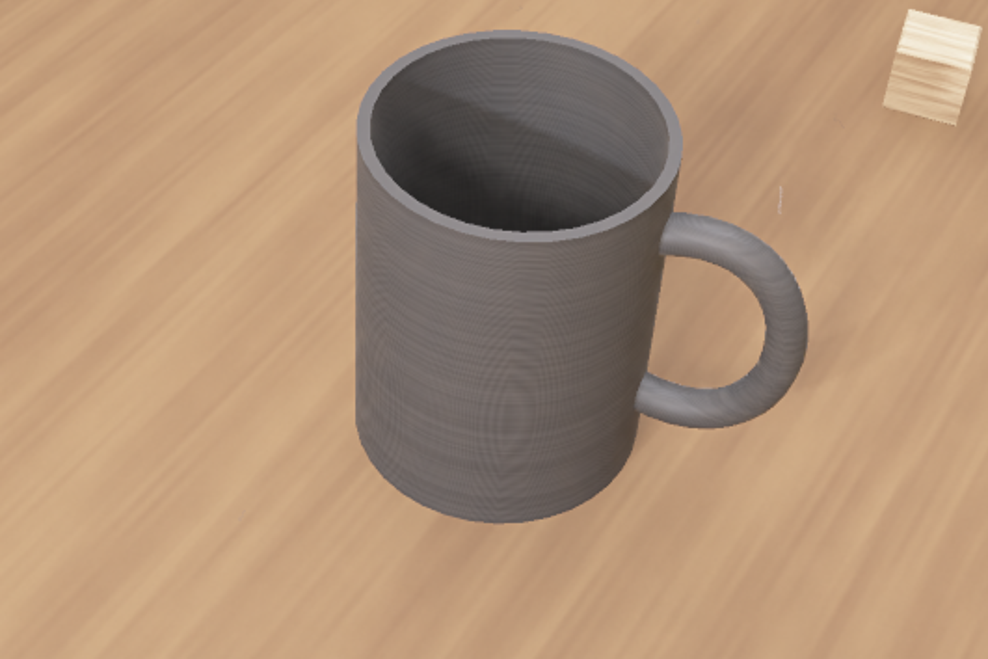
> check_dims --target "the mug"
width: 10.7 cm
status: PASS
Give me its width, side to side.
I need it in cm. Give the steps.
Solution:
Real size = 10.7 cm (as stated)
So the width is 10.7 cm.
